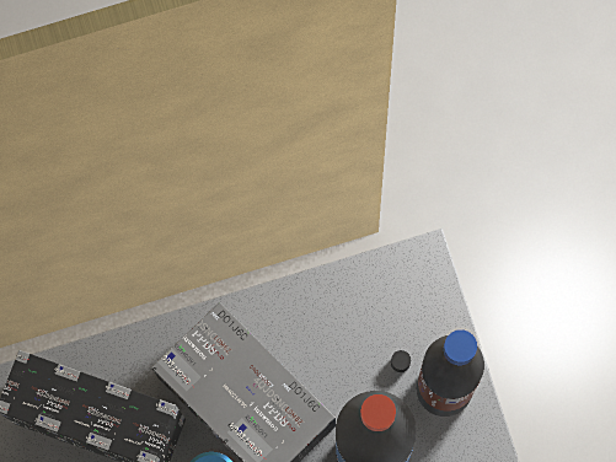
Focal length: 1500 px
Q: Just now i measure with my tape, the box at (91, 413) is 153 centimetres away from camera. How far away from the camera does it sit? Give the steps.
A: Depth ≈ 153.0 cm (your figure)
Answer: 153.0 cm
